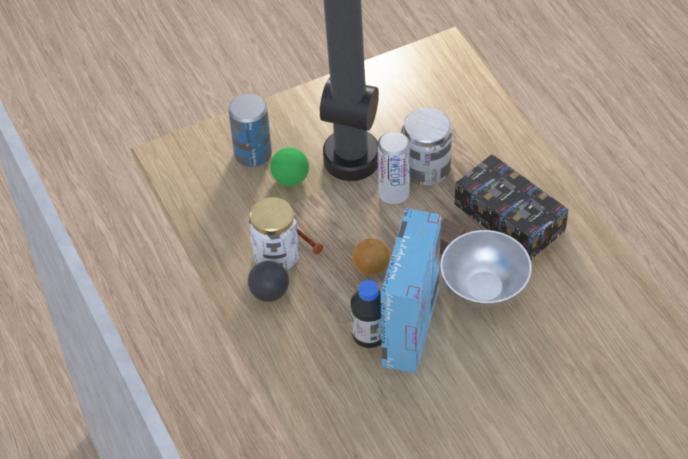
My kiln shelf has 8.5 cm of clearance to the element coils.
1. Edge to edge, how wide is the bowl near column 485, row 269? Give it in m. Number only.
0.15
